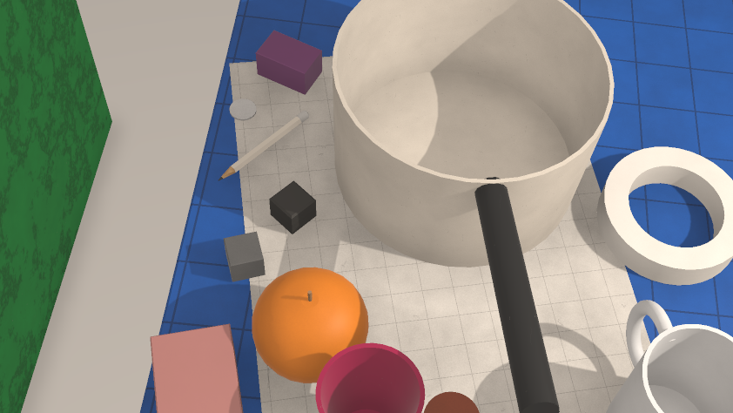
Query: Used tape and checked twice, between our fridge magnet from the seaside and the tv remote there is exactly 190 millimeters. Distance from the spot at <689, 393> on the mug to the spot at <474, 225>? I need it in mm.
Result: 191
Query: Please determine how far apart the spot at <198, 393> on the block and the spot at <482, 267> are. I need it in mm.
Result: 230
